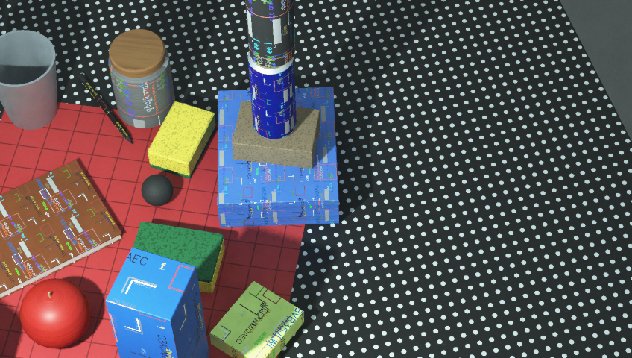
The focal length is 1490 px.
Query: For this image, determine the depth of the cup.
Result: The depth is 1.94 meters.
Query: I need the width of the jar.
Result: My estimate is 0.07 meters.
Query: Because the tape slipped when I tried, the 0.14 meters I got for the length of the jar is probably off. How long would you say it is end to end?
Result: I'd put the jar at 0.13 meters.
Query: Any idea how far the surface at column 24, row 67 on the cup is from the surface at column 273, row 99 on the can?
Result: roughly 0.38 meters
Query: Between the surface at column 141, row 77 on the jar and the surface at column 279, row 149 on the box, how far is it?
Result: roughly 0.2 meters
